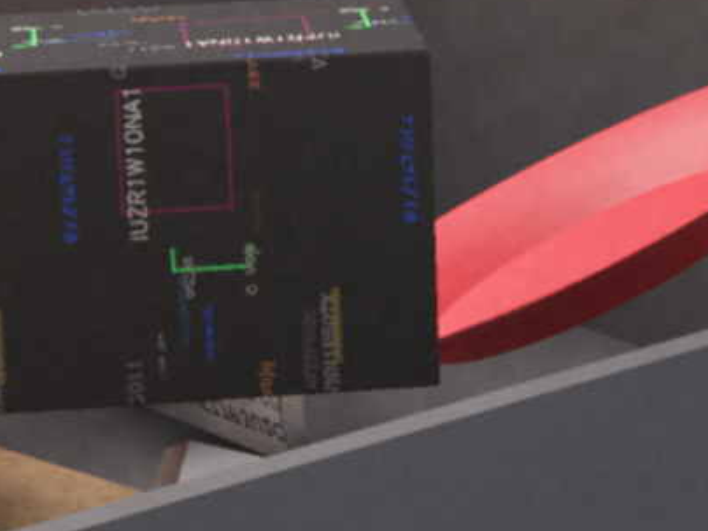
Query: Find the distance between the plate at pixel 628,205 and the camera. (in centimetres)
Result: Somewhere near 102.9 centimetres.
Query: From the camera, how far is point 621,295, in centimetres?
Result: Close to 94 centimetres.
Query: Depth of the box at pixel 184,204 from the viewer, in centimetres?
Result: 88.5 centimetres or so.
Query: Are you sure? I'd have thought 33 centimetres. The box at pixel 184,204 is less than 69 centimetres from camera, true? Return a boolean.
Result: False
